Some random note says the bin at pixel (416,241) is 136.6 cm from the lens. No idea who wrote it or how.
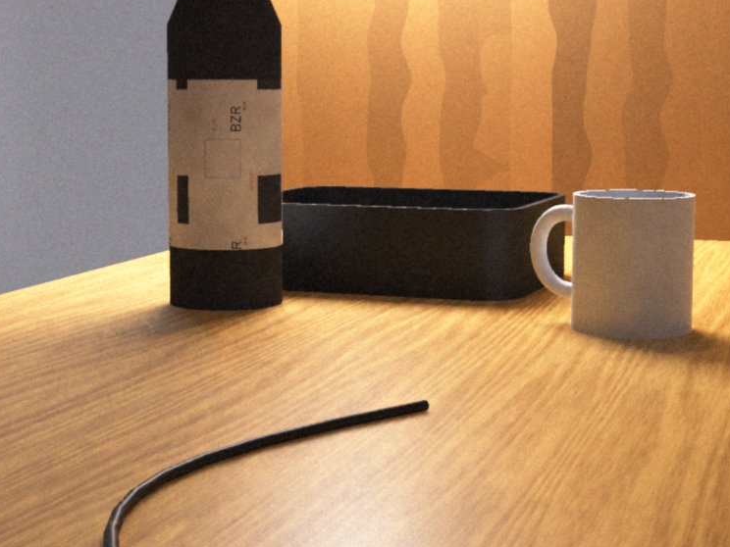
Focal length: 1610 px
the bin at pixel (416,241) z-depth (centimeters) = 111.1
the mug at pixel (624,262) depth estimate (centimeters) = 94.5
